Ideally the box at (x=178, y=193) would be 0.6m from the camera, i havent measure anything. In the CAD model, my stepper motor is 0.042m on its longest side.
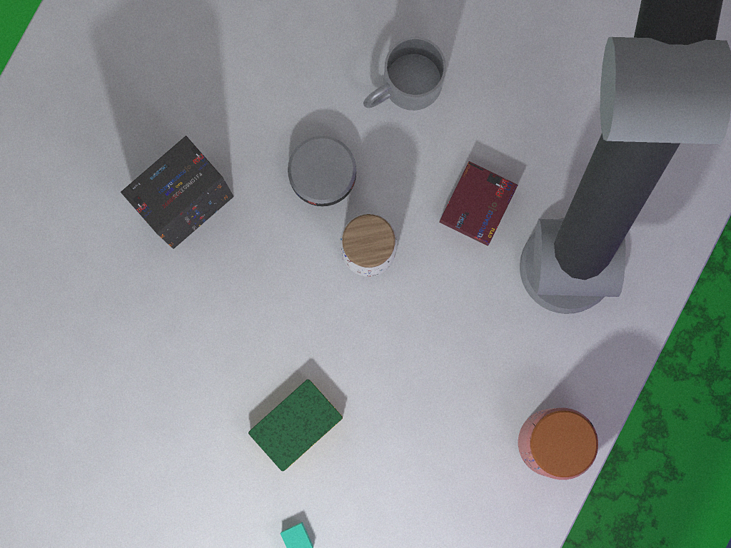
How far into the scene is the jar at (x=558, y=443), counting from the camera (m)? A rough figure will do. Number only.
1.9
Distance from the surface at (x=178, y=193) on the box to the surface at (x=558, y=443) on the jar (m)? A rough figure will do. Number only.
0.5
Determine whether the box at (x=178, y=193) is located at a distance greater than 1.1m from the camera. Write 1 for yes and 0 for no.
1
